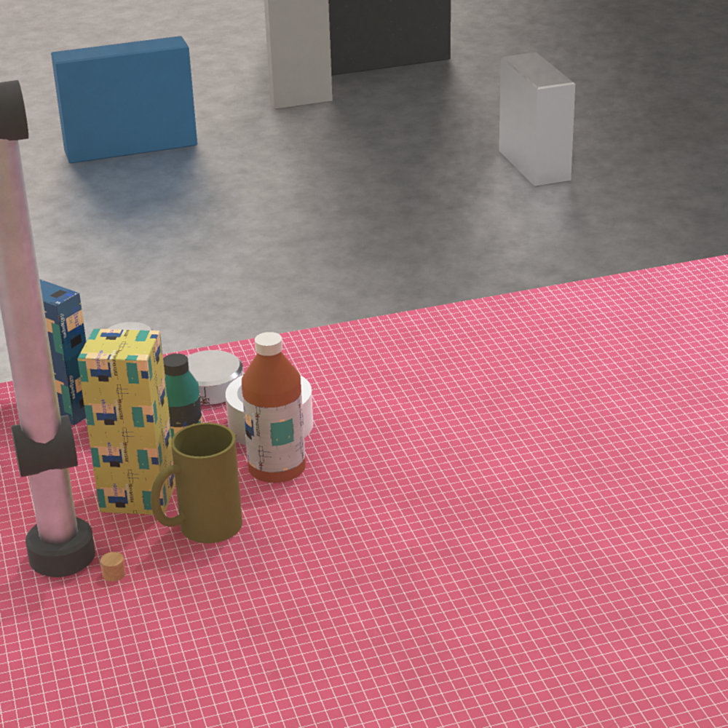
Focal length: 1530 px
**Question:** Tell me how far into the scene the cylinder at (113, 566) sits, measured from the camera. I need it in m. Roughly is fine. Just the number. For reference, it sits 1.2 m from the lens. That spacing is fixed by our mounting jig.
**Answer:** 1.2

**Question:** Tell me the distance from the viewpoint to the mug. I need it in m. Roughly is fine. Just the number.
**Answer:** 1.2

